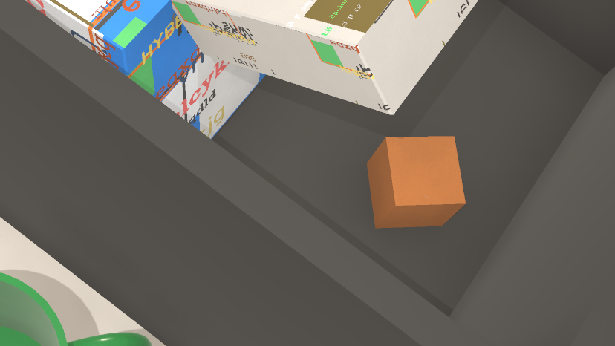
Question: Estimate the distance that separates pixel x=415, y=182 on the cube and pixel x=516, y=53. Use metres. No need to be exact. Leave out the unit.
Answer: 0.13

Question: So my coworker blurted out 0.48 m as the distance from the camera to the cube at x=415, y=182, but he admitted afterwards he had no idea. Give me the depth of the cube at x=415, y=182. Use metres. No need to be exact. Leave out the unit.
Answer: 0.52

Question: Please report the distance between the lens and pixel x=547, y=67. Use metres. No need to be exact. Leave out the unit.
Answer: 0.6

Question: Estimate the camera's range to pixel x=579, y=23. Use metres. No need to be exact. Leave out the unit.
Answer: 0.59

